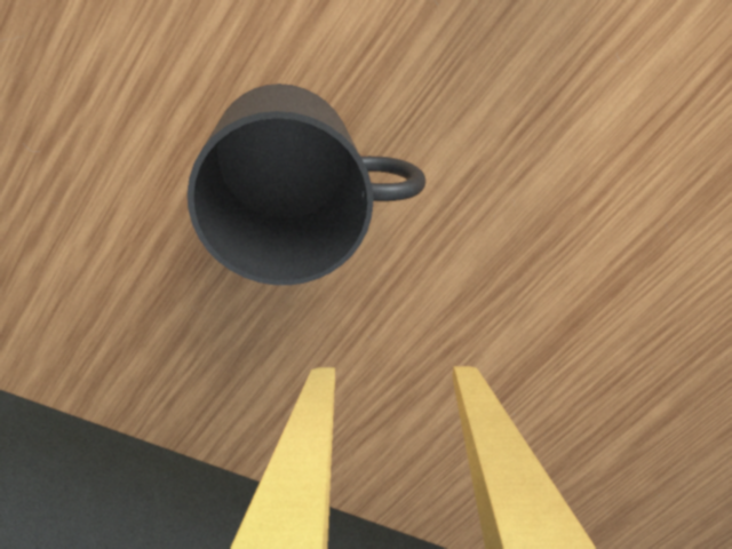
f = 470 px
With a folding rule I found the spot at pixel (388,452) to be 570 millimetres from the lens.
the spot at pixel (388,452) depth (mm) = 570
